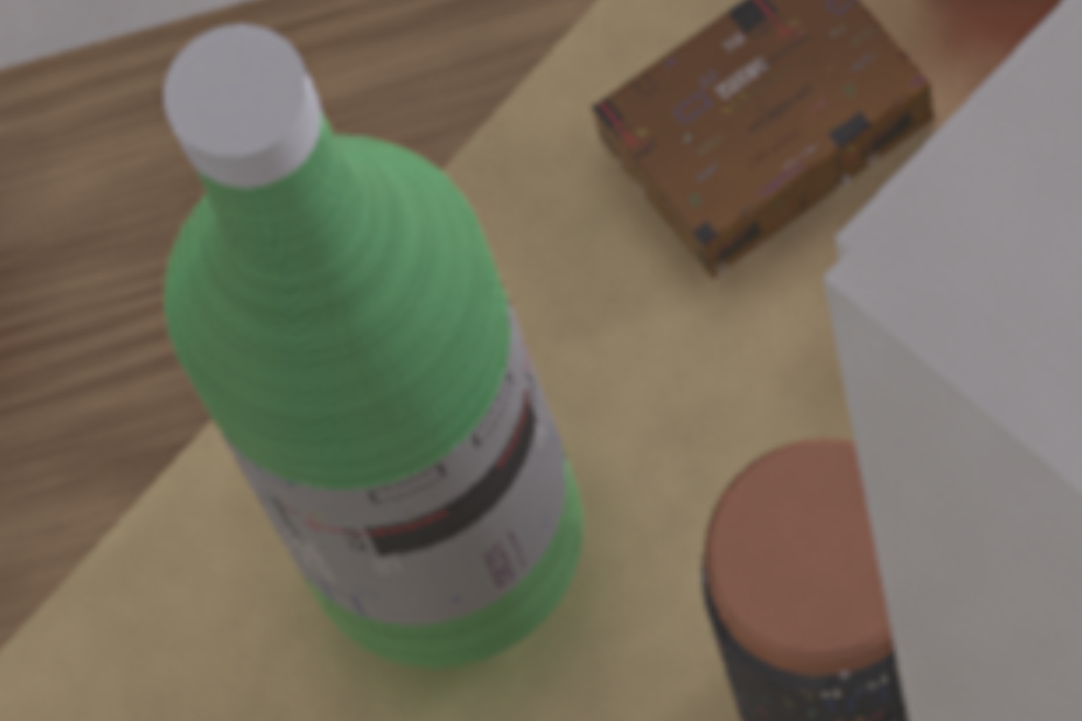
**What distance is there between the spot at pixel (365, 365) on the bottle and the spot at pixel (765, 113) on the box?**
23.6 cm.

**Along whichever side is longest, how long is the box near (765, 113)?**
8 cm.

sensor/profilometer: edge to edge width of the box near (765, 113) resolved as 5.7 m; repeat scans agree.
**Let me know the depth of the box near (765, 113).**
128.2 cm.

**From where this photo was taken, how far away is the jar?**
111.6 cm.

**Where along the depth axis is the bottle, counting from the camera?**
106.7 cm.

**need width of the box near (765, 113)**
I think there's been a mix-up: it looks like 5.7 cm, not 5.7 m.

